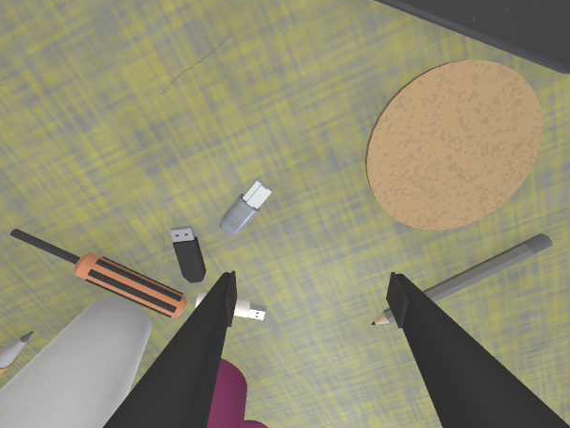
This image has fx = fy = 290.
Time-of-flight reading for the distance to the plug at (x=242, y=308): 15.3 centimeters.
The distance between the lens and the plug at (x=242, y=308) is 15.3 centimeters.
